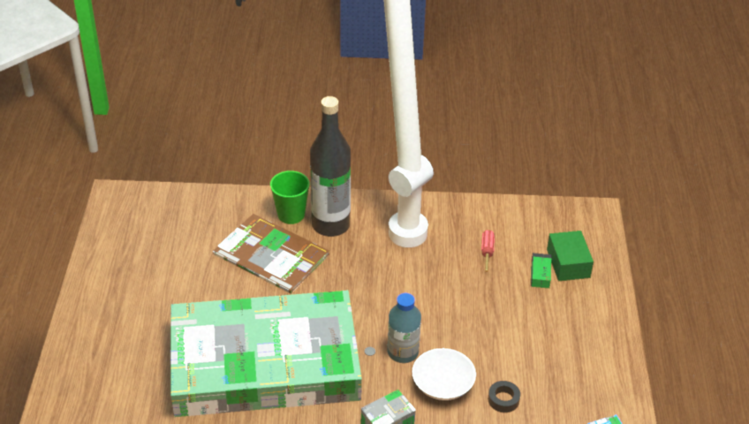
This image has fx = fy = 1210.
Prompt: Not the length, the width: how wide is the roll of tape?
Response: approx. 0.05 m

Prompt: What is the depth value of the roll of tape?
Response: approx. 2.03 m

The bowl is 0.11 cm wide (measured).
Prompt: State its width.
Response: 0.11 cm can't be right. It looks like about 0.11 m.

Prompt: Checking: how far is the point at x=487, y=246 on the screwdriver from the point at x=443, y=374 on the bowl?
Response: approx. 0.31 m

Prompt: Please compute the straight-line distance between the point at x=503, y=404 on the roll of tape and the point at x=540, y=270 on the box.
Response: approx. 0.32 m

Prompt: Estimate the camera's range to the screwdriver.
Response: approx. 2.3 m

